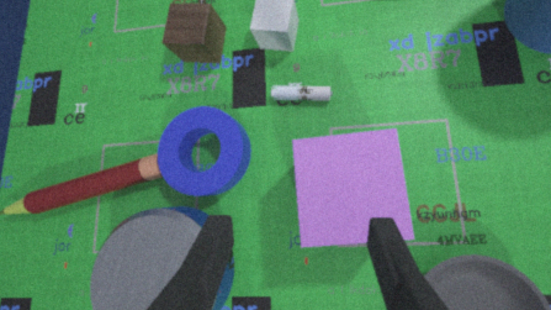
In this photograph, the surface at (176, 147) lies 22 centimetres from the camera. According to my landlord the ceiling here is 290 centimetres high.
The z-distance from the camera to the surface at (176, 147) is 22 centimetres.
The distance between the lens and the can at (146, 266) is 19 centimetres.
